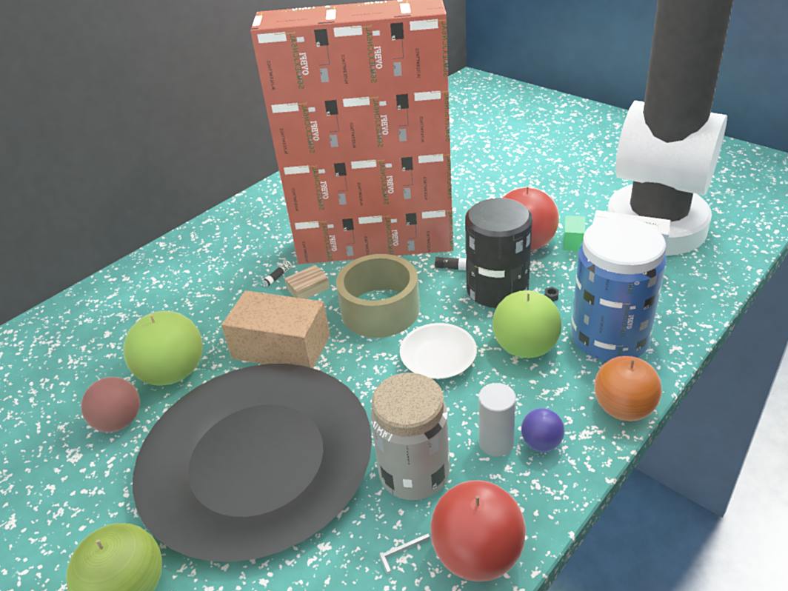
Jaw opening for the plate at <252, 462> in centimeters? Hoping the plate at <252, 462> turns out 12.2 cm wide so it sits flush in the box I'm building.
22
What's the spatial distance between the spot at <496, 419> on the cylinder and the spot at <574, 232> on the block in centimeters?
33.6
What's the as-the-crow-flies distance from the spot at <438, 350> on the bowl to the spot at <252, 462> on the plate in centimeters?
22.6
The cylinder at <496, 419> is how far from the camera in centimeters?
62.5
